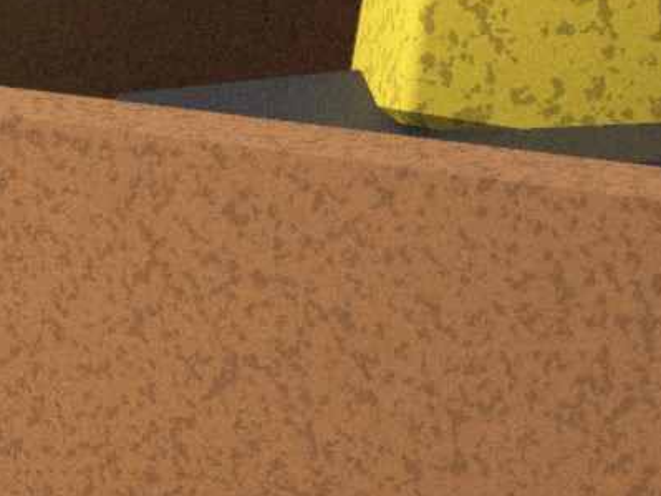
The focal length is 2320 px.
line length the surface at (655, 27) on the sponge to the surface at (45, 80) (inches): 4.7
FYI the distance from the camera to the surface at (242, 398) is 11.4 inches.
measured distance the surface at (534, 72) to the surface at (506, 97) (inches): 0.2
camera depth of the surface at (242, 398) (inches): 11.4
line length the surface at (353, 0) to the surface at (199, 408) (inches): 8.9
